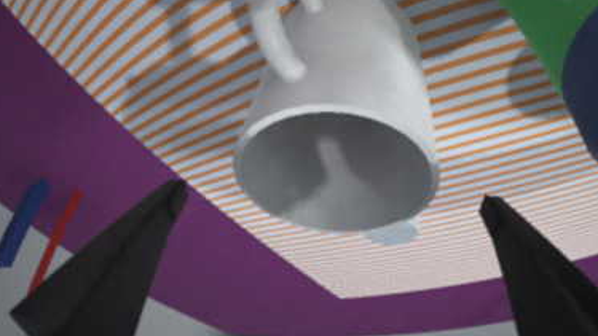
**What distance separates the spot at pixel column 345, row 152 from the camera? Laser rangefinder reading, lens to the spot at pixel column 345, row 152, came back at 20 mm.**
Roughly 20.1 cm. The 20 mm figure must have the wrong number or unit.

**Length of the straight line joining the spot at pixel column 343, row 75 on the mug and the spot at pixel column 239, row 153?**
4.9 cm

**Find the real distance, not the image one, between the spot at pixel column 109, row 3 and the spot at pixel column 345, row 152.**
18.5 cm

